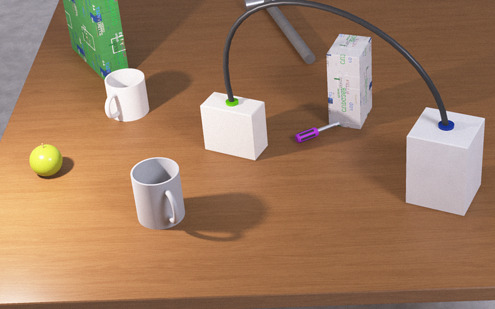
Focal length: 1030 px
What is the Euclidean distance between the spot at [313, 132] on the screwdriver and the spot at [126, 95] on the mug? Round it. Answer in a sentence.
As the crow flies, the spot at [313, 132] on the screwdriver to the spot at [126, 95] on the mug is 0.4 m.
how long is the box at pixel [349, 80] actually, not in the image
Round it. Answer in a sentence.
Along its longest axis, the box at pixel [349, 80] measures 0.2 m.
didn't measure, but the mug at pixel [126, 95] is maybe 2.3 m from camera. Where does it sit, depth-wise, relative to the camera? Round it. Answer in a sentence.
The mug at pixel [126, 95] is at a depth of 2.1 m.
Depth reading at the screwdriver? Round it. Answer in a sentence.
The depth at the screwdriver is 2 m.
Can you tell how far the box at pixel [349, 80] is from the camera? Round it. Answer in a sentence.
The range from the camera to the box at pixel [349, 80] is 2 m.
